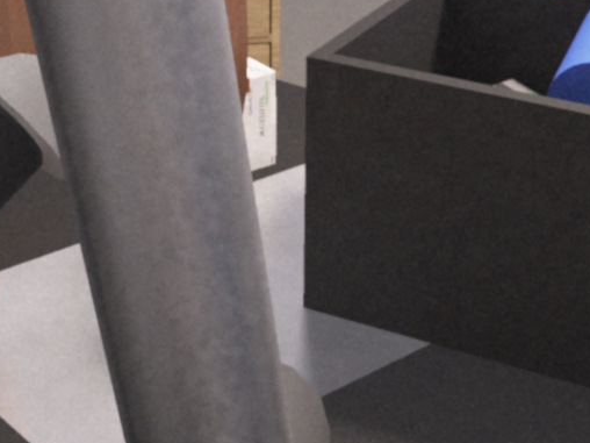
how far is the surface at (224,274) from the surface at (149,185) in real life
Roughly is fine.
Straight line: 0.04 m.

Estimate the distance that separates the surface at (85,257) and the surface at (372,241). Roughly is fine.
That's roughly 0.37 m.

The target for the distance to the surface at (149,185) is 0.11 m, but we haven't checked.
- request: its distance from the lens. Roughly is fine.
Around 0.46 m.

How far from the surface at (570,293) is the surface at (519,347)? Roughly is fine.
Close to 0.05 m.

